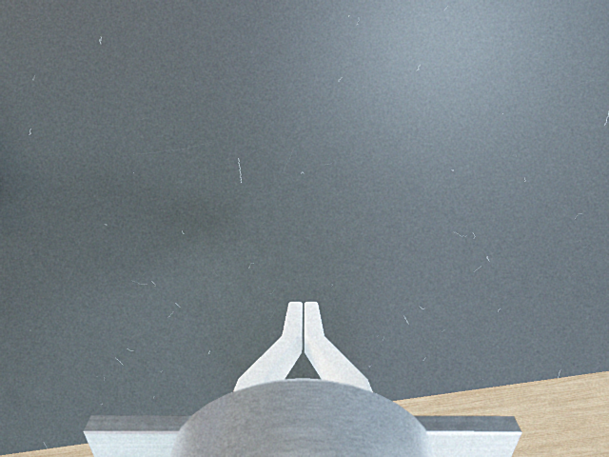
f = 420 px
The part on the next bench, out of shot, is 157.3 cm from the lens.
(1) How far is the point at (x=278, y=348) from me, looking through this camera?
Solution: 15.2 cm
